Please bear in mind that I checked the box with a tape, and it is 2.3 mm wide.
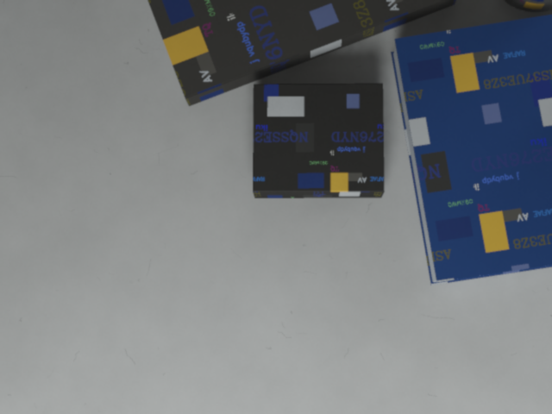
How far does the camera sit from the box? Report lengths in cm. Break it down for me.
2.3 mm can't be right, so I'll go by the picture.
Actual span ≈ 8.9 cm
Edges: (253, 141), (383, 141)
Span in pixels = 383 − 253 = 130 px
Focal length ≈ 990 px
Distance from the camera = focal length × actual span ÷ span in pixels = 990 × 8.9 ÷ 130 = 67.8 cm
